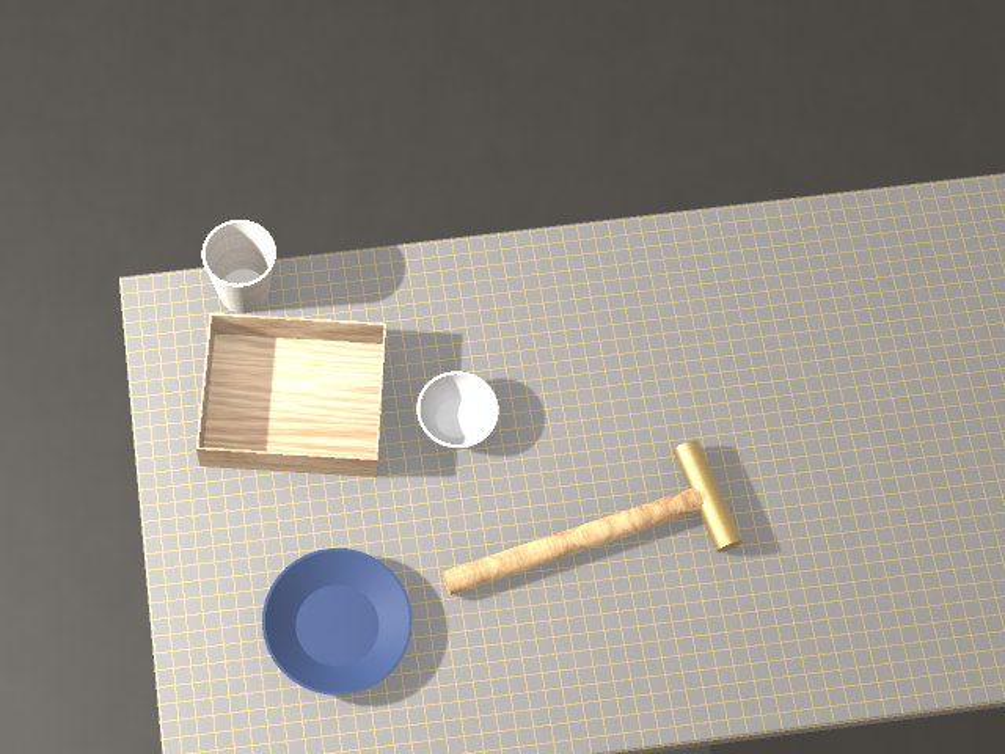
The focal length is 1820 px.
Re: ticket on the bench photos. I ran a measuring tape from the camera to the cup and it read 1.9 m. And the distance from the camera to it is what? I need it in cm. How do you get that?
Distance from the camera ~ 190.0 cm (as stated)
Answer: 190.0 cm
